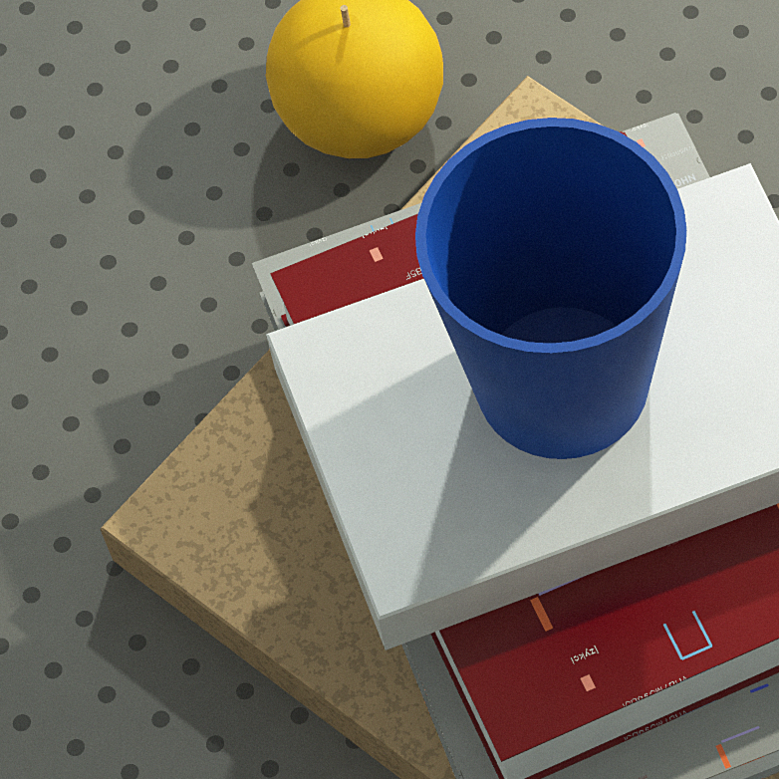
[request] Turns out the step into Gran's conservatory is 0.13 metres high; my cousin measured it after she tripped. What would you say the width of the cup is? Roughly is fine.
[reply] around 0.07 metres
